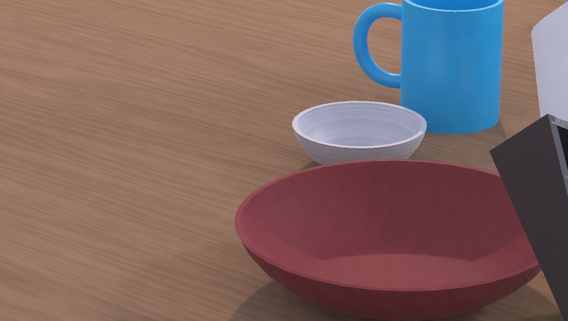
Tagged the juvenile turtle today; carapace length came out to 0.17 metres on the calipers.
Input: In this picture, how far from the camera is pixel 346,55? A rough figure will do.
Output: 1.4 metres
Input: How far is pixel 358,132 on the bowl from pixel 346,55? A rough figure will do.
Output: 0.19 metres
